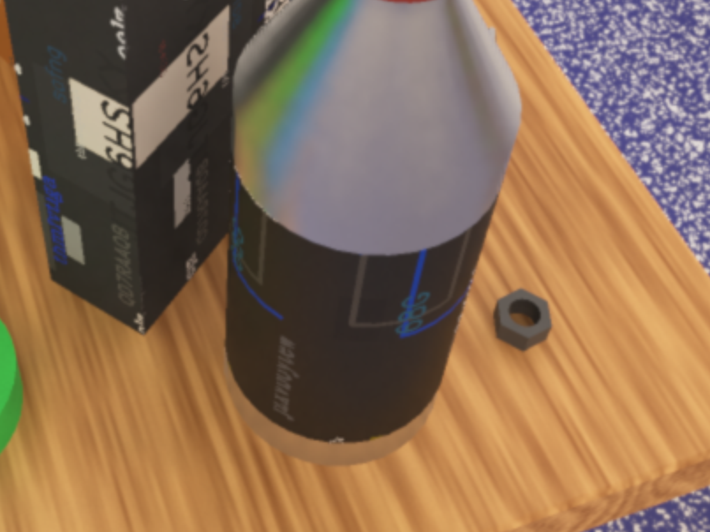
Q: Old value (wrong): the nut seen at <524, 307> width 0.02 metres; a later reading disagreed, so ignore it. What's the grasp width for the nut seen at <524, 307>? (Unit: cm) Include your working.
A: Depth ≈ 38.1 cm
Opposite edges: (496, 306), (548, 332)
Size in the image = √((548 − 496)² + (332 − 306)²) = 58 px
Focal length ≈ 1210 px
Real size = depth × size in the image ÷ focal length = 38.1 × 58 ÷ 1210 = 1.8 cm
